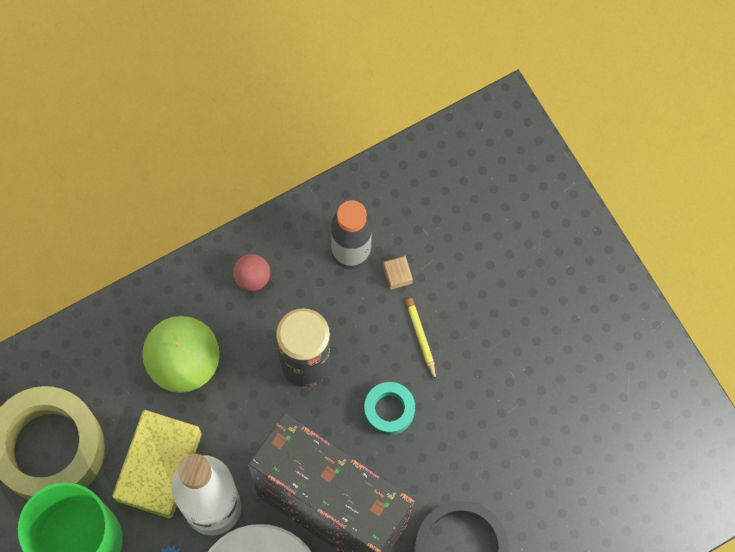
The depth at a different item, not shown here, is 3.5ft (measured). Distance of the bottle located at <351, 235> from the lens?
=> about 5.5ft
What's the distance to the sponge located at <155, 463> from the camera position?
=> about 5.5ft
